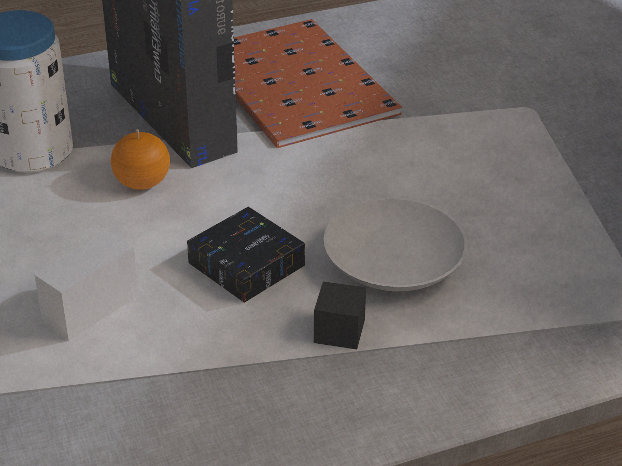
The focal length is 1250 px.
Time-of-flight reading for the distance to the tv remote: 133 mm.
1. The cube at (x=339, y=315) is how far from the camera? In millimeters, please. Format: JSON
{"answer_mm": 1079}
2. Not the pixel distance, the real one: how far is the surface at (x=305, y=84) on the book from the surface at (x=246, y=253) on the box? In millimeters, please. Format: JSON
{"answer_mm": 334}
